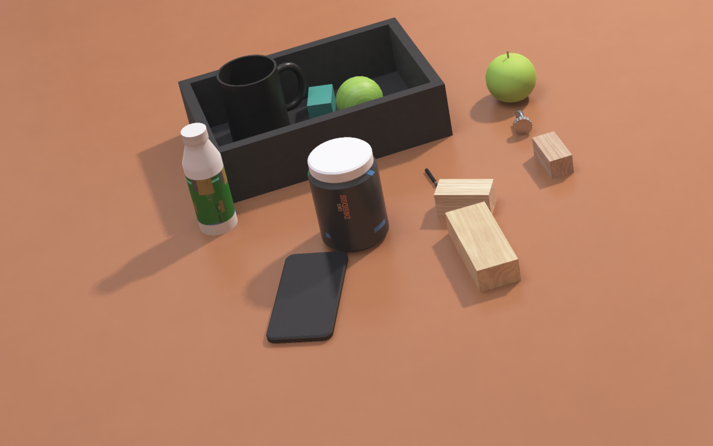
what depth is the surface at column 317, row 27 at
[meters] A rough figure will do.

2.3 metres

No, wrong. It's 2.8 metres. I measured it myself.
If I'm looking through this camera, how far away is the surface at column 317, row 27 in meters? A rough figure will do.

2.8 metres

